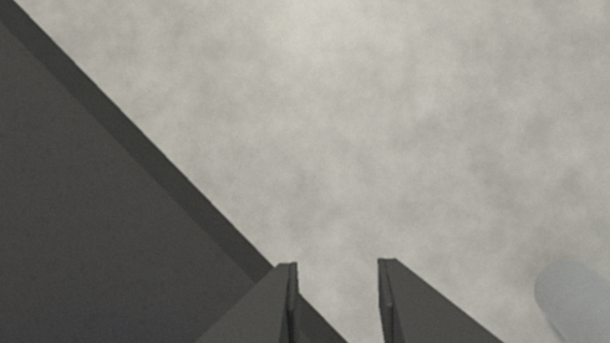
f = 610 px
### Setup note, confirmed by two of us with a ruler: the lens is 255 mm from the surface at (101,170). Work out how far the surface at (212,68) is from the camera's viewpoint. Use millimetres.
1253

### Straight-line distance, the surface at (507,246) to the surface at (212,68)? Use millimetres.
694

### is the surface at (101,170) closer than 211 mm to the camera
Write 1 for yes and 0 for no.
0

